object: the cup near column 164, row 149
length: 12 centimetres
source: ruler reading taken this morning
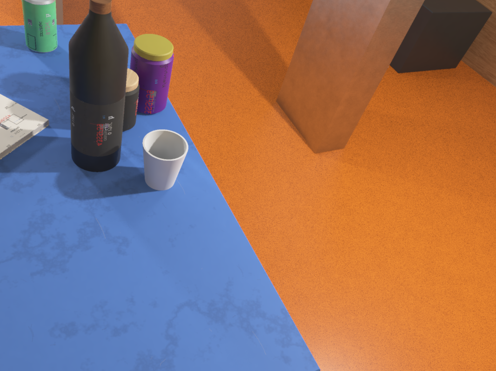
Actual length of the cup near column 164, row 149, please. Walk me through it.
True size = 12.0 cm, as given
No estimate is needed, so the answer is 12.0 cm.
